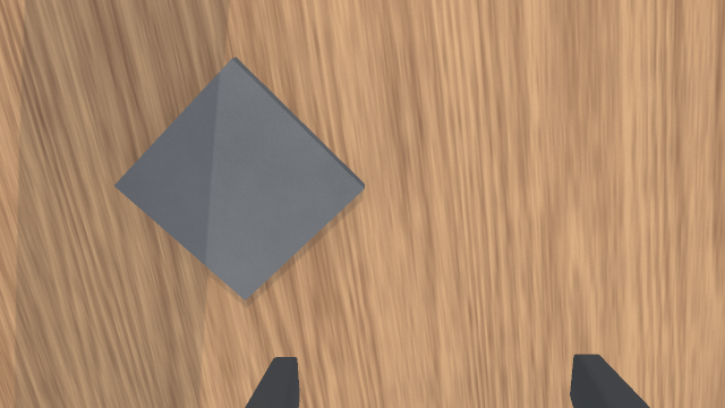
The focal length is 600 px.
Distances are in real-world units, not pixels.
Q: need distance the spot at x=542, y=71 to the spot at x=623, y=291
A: 9.7 cm
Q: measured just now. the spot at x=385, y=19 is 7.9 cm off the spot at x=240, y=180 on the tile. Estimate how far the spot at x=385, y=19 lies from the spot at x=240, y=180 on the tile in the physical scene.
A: 7.9 cm
